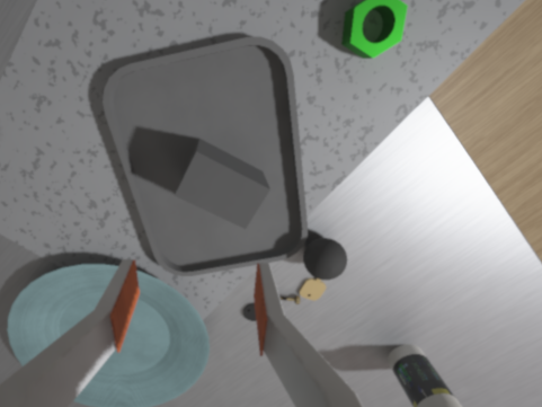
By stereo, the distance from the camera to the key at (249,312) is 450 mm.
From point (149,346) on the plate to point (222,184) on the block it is 305 mm.
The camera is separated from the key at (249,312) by 450 mm.
